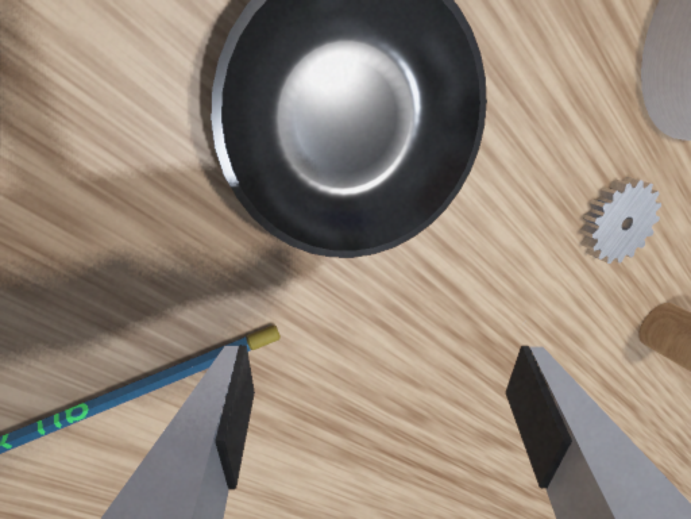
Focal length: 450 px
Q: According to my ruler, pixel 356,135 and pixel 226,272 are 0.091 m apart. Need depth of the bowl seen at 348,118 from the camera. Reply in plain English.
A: The bowl seen at 348,118 is at a depth of 0.205 m.
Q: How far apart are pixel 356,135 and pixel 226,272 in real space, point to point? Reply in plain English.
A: From pixel 356,135 to pixel 226,272 it is 0.091 m.
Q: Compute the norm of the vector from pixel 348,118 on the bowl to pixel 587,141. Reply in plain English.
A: Measured in 3D, the distance from pixel 348,118 on the bowl to pixel 587,141 is 0.151 m.
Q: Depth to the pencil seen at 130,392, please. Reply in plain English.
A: The z-distance from the camera to the pencil seen at 130,392 is 0.217 m.
